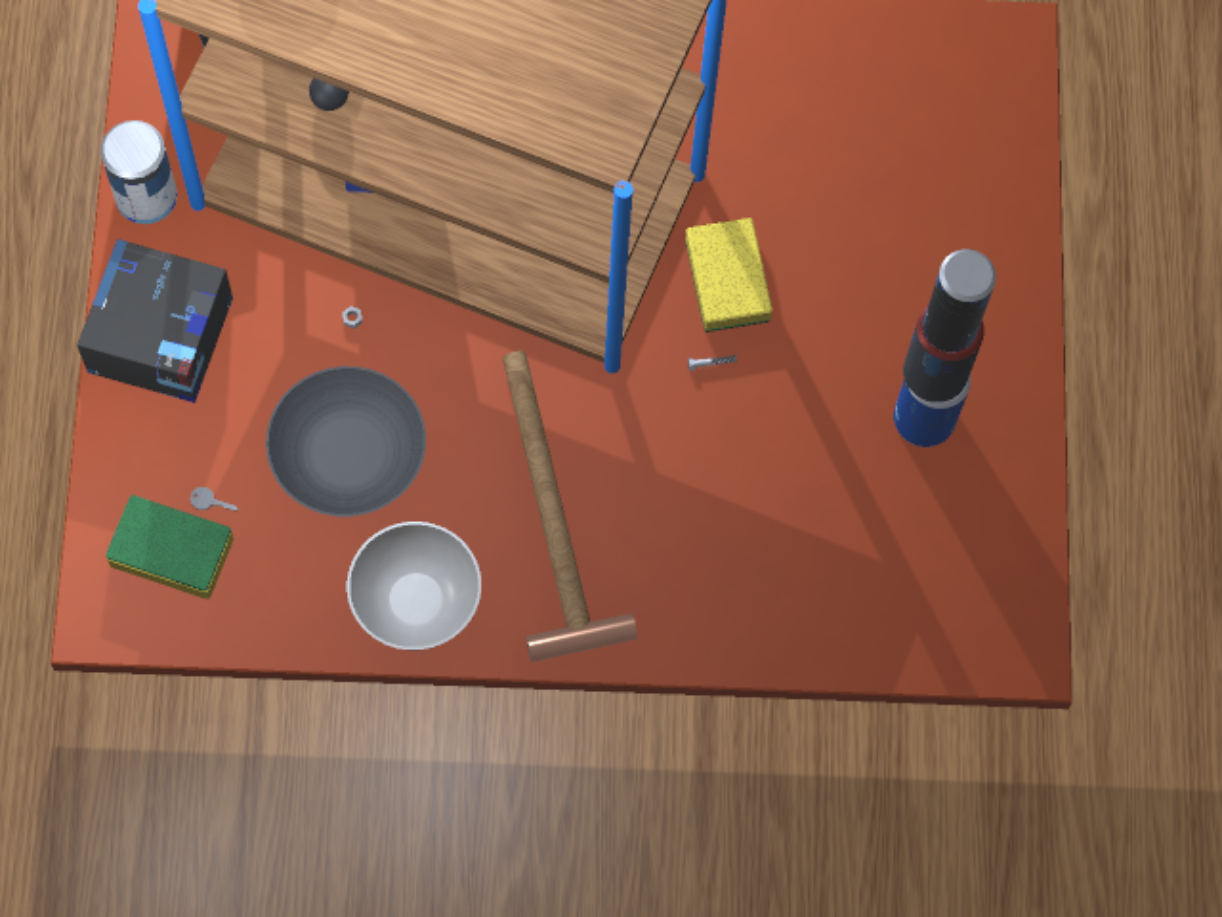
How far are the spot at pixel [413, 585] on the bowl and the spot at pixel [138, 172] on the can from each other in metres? About 0.51m.
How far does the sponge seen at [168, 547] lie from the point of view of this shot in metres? About 3m.
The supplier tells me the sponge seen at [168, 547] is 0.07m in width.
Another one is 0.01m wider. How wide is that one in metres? 0.08m.
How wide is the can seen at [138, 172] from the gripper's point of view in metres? About 0.06m.
